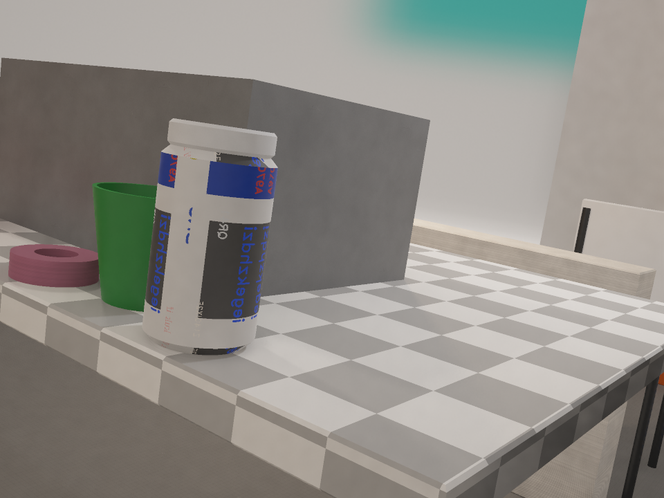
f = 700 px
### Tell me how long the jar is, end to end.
13.1 cm

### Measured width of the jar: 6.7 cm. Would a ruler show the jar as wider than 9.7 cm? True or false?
false

